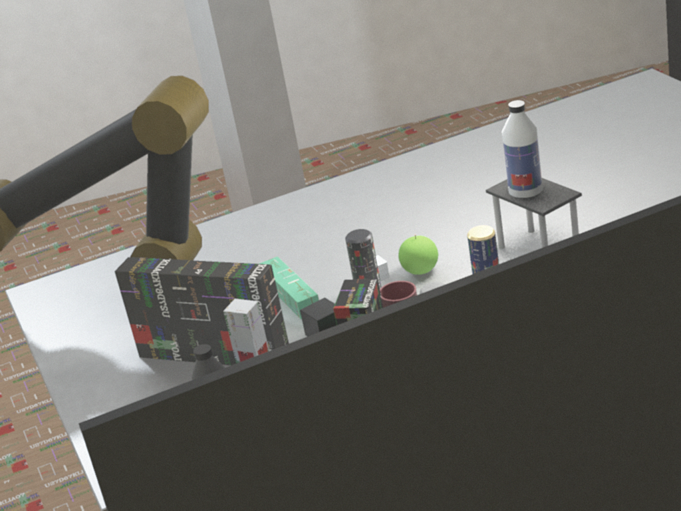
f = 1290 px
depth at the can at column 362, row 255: 2.48 m
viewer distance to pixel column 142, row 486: 1.73 m
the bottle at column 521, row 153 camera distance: 2.47 m
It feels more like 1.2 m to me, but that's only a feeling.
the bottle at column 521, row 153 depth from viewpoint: 2.47 m
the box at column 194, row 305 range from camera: 2.36 m
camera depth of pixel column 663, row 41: 5.2 m
